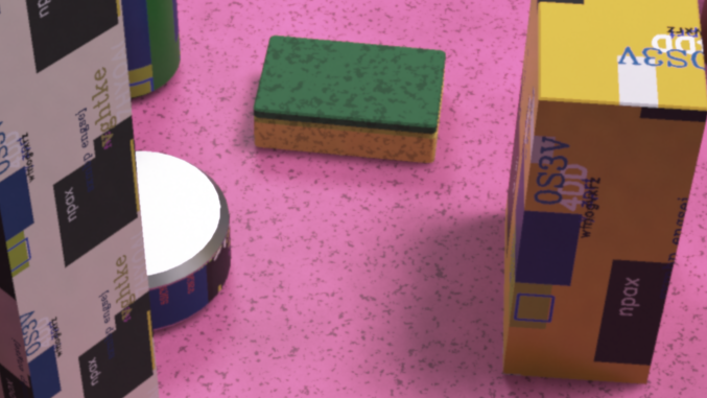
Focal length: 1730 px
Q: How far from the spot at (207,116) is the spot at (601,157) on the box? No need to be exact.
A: 10 inches.
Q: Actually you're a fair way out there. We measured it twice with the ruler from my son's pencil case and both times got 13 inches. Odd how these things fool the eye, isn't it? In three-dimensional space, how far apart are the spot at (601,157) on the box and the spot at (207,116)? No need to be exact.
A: 13 inches.
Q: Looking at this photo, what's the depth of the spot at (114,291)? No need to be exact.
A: 32 inches.
